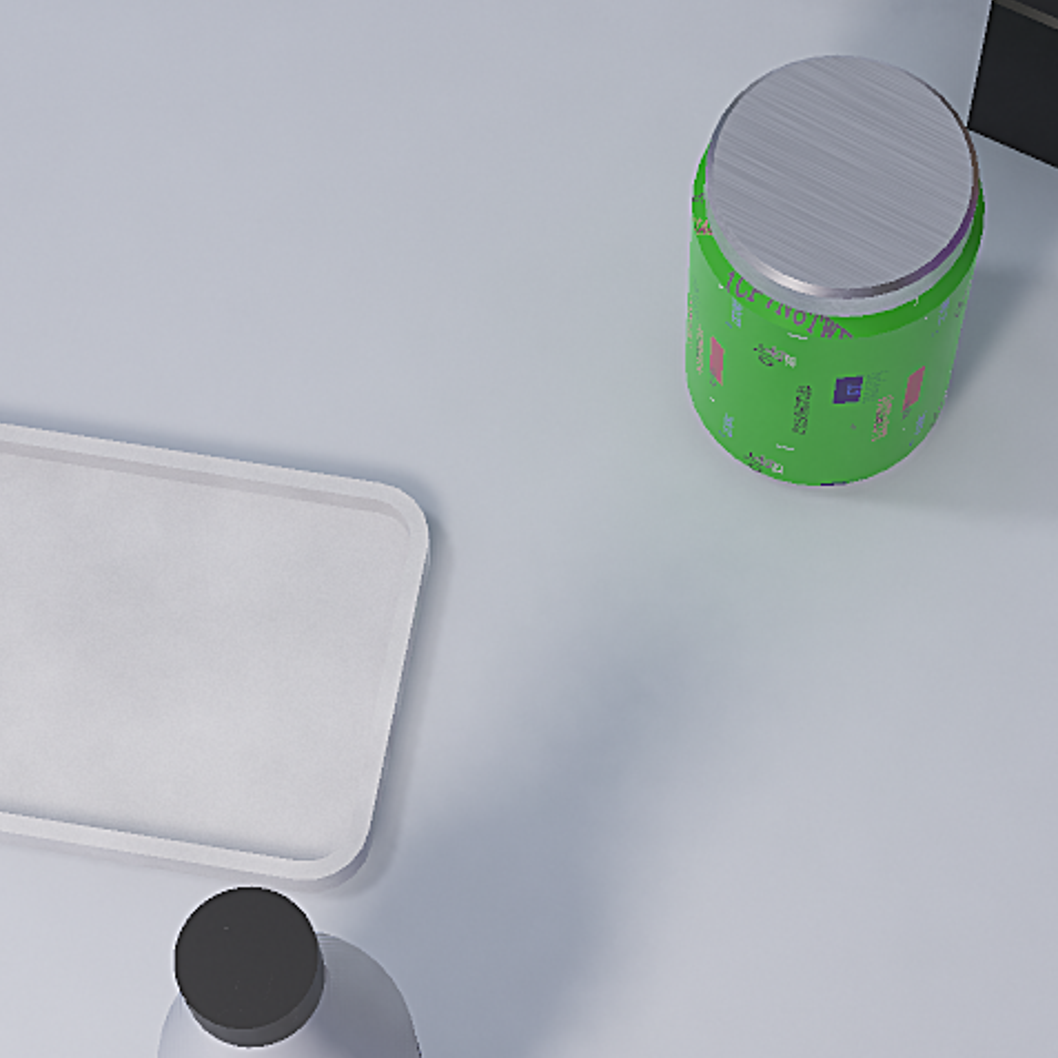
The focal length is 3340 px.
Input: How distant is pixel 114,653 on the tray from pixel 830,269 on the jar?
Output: 245 mm
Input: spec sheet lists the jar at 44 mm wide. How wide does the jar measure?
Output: 44 mm
